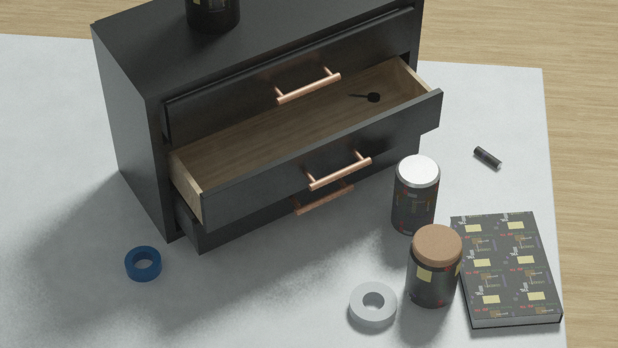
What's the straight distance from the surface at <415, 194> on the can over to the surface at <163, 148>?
0.37 meters
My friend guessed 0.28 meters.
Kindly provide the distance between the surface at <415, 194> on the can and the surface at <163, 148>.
0.37 meters
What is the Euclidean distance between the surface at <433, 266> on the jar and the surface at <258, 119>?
0.37 meters
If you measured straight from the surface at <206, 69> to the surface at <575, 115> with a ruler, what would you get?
1.82 meters
